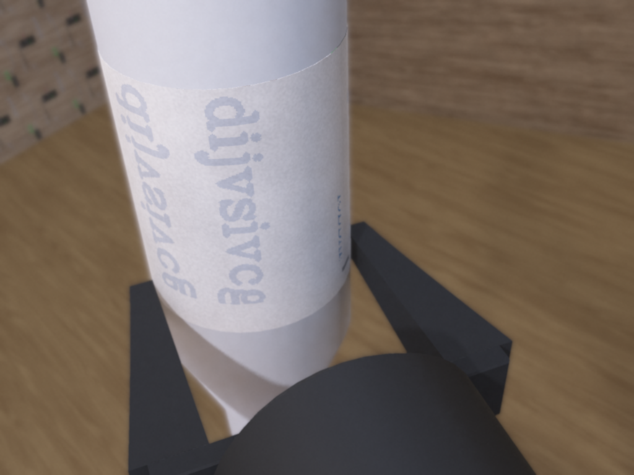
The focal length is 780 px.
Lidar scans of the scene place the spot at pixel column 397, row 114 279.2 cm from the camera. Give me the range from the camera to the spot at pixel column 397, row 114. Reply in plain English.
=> In camera coordinates, the spot at pixel column 397, row 114 has a depth of 279.2 cm.
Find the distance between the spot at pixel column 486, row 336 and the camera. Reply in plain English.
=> The camera sees the spot at pixel column 486, row 336 at a depth of 20.6 cm.
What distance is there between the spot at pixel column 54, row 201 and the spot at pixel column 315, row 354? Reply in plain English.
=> The direct distance between the spot at pixel column 54, row 201 and the spot at pixel column 315, row 354 works out to 266.6 cm.
